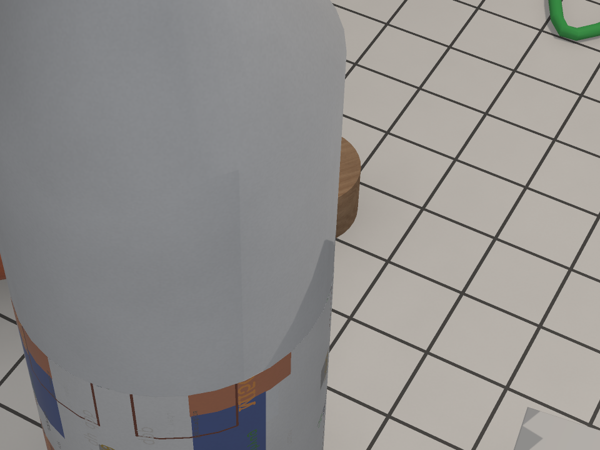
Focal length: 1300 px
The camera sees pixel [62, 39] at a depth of 260 millimeters.
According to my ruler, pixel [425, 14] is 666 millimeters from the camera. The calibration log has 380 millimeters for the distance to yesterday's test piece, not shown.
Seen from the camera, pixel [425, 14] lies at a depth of 666 millimeters.
